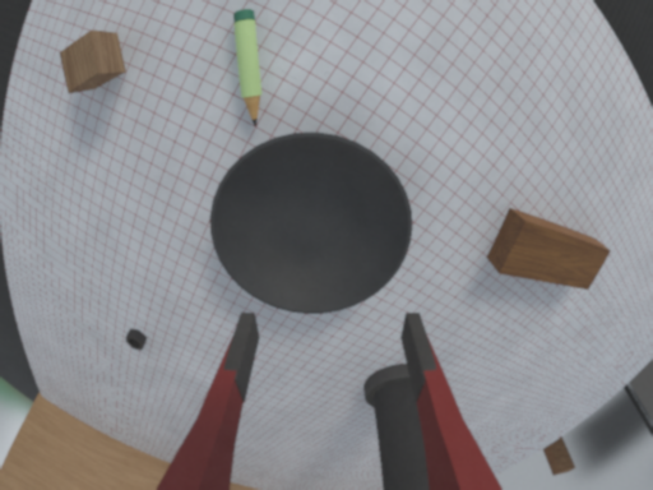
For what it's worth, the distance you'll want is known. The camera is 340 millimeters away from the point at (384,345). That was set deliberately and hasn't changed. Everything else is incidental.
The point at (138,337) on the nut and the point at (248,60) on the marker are 335 millimeters apart.
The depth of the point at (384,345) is 340 millimeters.
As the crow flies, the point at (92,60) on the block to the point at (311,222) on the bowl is 224 millimeters.
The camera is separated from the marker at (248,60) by 180 millimeters.
